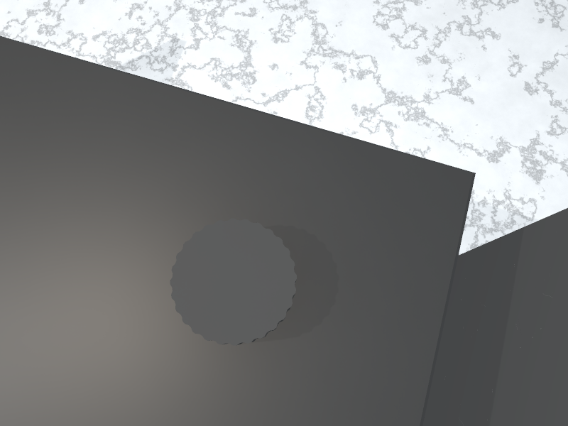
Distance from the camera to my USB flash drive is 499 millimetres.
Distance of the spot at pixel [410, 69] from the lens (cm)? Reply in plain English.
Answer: The depth is 113 cm.
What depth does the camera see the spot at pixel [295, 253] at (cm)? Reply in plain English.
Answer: Looks like 22.3 cm.
